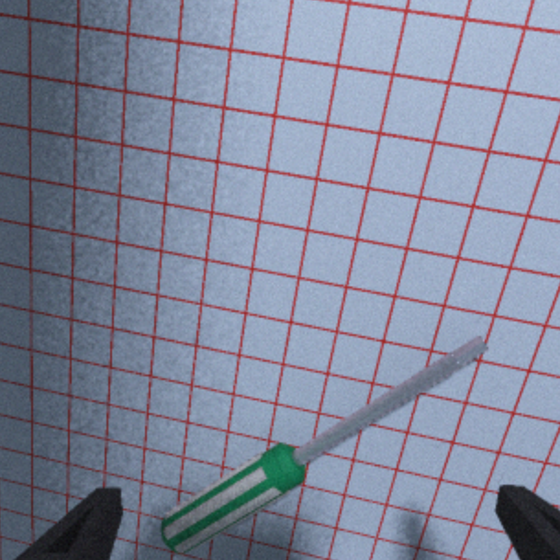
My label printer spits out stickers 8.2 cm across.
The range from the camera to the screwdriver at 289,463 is 18.8 cm.
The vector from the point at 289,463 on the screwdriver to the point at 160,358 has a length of 6 cm.
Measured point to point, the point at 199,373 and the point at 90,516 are 10.1 cm apart.
